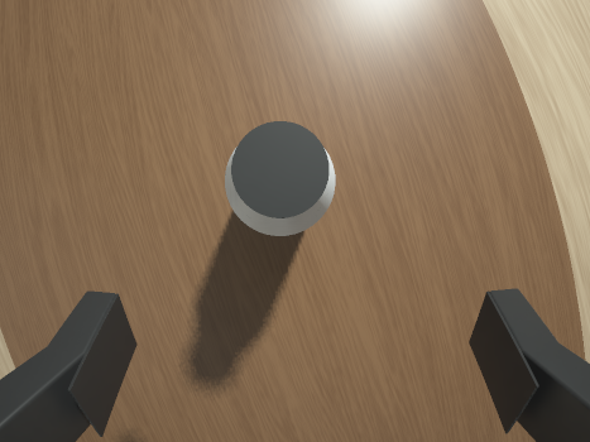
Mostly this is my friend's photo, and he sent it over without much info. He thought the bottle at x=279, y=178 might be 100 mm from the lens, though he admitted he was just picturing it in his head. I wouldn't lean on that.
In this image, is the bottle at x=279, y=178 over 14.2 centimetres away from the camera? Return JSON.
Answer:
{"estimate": false}
